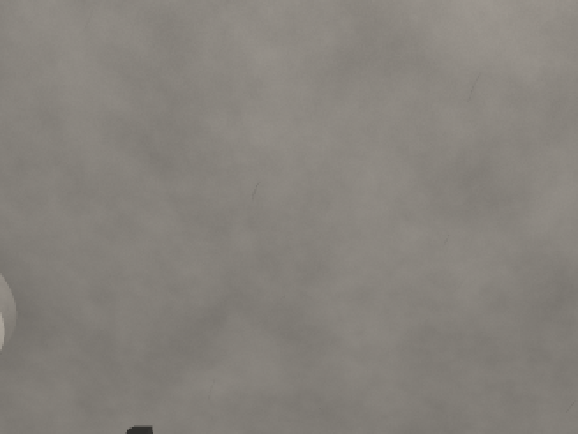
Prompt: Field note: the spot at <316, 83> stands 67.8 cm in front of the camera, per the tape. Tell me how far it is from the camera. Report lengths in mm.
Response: 678

